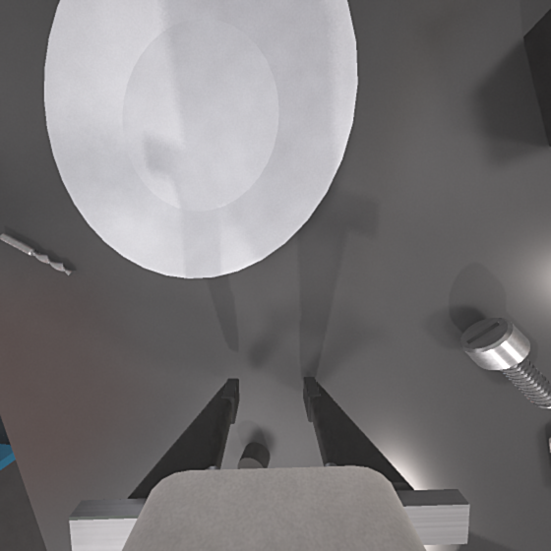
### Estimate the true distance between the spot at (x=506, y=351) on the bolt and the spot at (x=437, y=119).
10.7 cm

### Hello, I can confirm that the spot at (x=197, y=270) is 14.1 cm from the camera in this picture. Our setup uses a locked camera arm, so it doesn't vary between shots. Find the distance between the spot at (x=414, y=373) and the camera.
The camera is 14.1 cm from the spot at (x=414, y=373).

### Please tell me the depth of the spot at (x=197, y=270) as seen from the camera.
It's 14.1 cm away.

